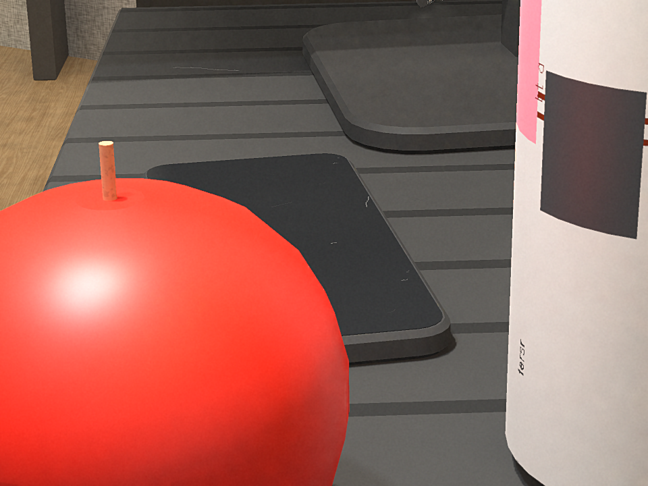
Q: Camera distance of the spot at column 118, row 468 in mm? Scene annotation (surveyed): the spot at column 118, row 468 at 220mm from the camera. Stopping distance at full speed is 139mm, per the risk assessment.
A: The camera sees the spot at column 118, row 468 at a depth of 220mm.
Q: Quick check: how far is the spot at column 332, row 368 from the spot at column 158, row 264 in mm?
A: The straight-line distance between the spot at column 332, row 368 and the spot at column 158, row 264 is 36mm.
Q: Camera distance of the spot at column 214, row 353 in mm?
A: The spot at column 214, row 353 sits 225mm from the camera.
